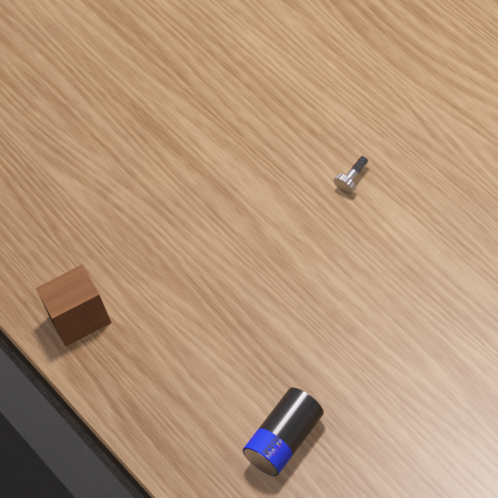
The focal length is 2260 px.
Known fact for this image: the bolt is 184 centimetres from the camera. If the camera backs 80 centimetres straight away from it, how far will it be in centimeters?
264 centimetres
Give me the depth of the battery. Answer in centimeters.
about 169 centimetres
